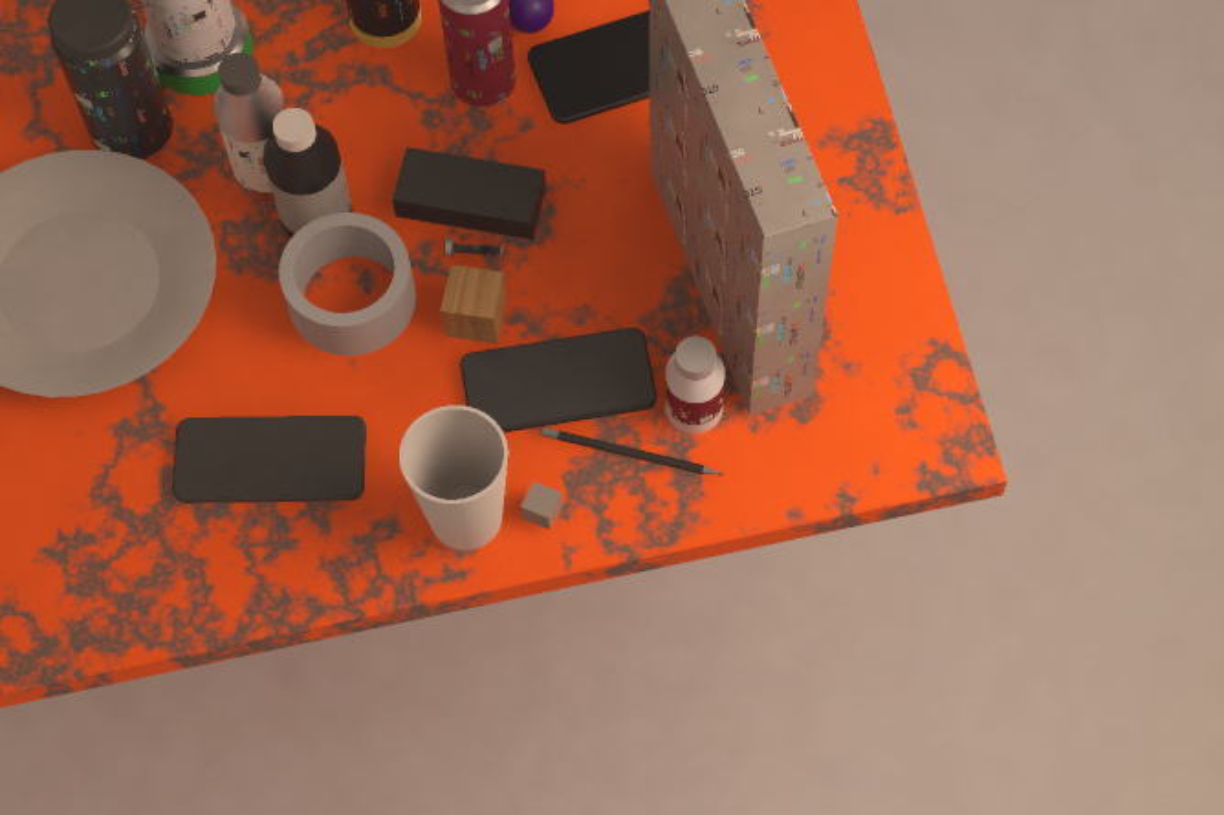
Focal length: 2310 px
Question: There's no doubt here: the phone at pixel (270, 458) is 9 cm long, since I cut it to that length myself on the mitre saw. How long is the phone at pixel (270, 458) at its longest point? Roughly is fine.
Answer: It's 9 cm long.

